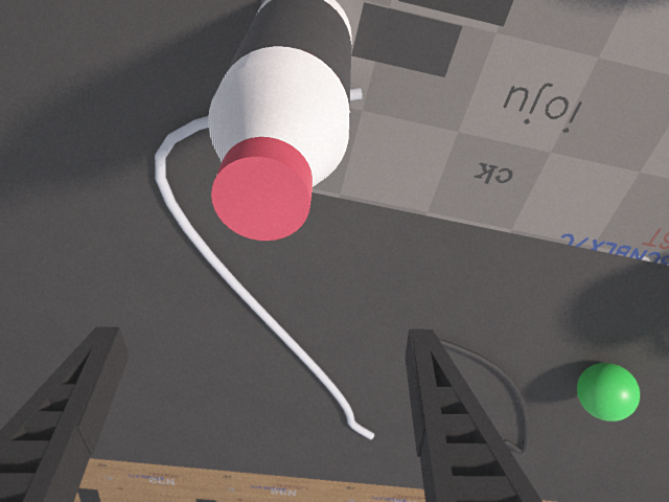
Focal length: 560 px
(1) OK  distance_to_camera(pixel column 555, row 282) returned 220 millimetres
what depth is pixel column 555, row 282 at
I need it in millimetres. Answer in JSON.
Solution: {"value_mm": 220}
